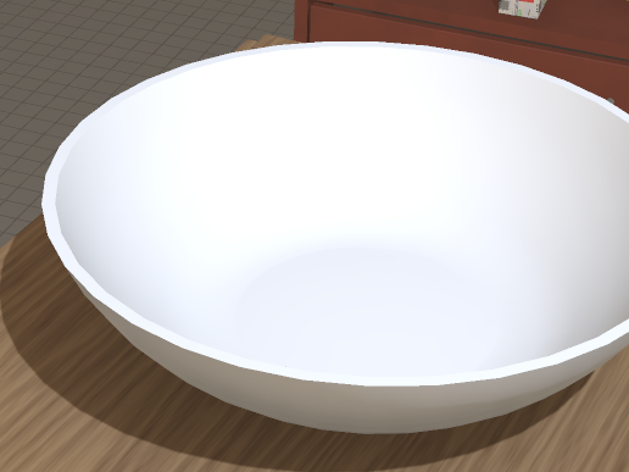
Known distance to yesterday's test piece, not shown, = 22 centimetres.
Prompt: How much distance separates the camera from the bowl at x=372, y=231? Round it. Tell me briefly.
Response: Along the camera's viewing axis, the bowl at x=372, y=231 is 48 centimetres out.

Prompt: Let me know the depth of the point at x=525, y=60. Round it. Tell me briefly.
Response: The distance from the camera to the point at x=525, y=60 is 200 centimetres.

